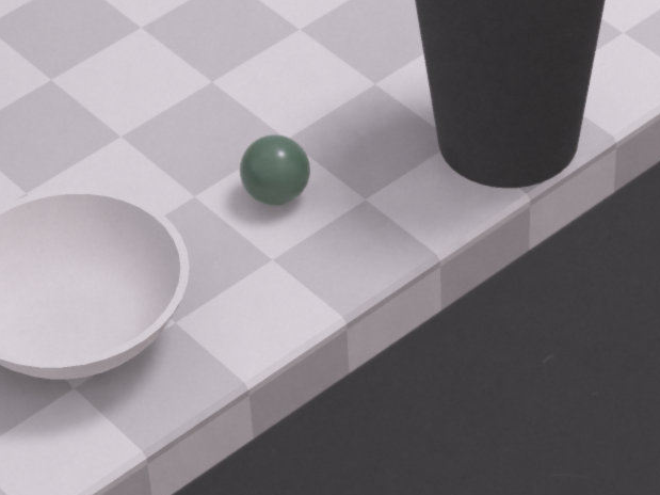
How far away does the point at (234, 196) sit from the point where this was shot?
919 millimeters

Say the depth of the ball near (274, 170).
896 millimeters

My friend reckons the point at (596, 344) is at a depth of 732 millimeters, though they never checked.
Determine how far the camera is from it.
1835 millimeters

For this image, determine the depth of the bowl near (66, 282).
887 millimeters

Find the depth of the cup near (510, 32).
851 millimeters

